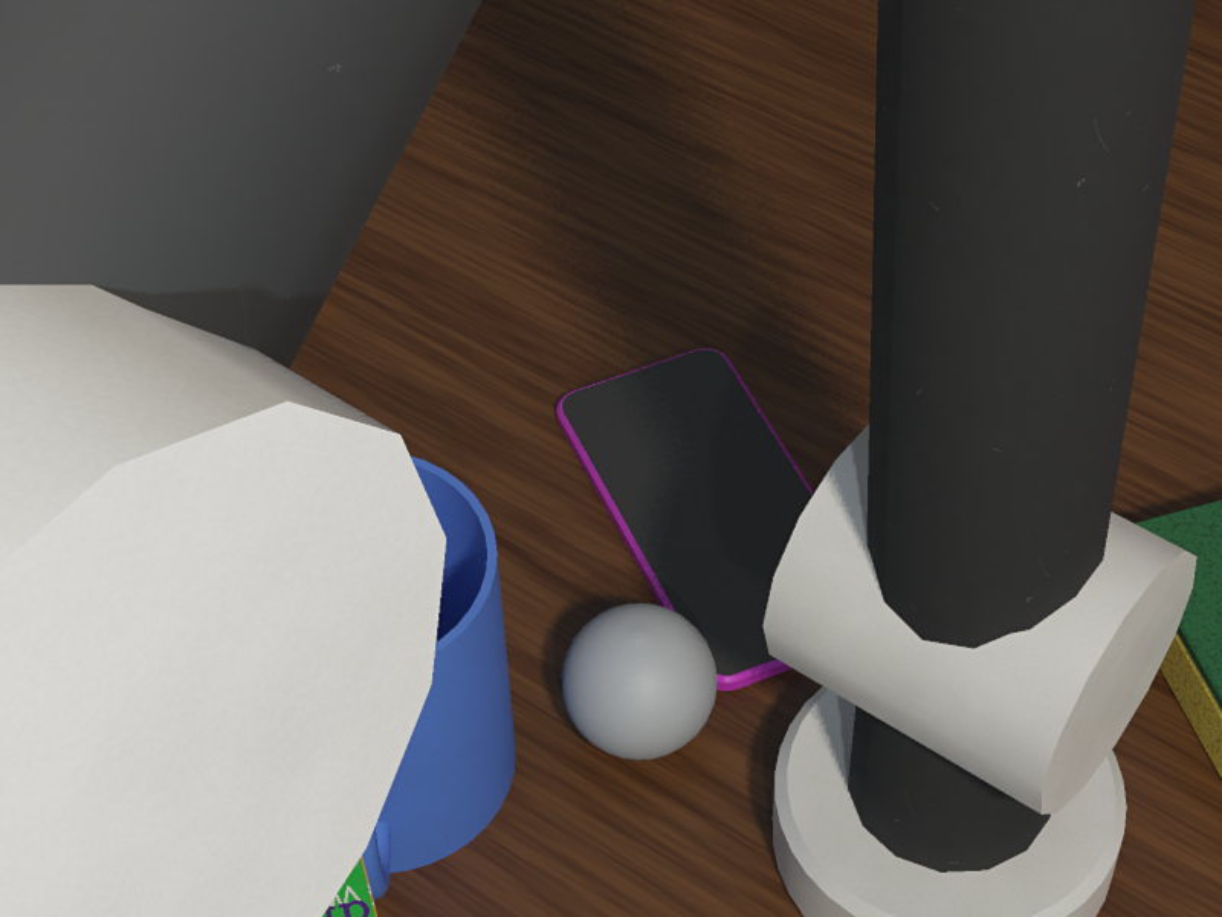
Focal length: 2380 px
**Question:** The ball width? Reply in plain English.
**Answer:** Maybe 5.2 centimetres.

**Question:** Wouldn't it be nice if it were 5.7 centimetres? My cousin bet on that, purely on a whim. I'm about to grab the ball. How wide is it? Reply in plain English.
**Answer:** Just about 5.2 centimetres.

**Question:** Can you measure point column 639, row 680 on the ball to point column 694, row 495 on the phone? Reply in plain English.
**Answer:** ~12.2 centimetres

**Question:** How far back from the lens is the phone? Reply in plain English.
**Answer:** Close to 90.1 centimetres.

